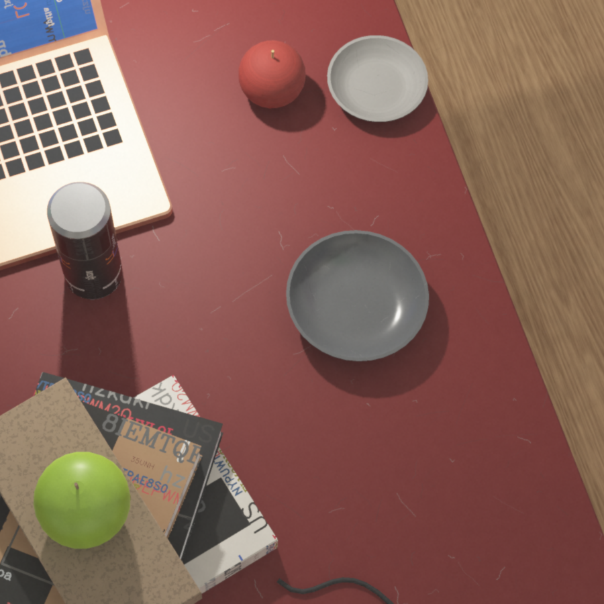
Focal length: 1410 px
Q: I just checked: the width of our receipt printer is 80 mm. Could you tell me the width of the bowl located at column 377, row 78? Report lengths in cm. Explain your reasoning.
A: Depth ≈ 135.1 cm
Endpoints: (327, 78), (427, 78)
Size in the image = 427 - 327 = 100 px
True size = depth × size in the image / focal length = 135.1 × 100 / 1410 = 9.6 cm
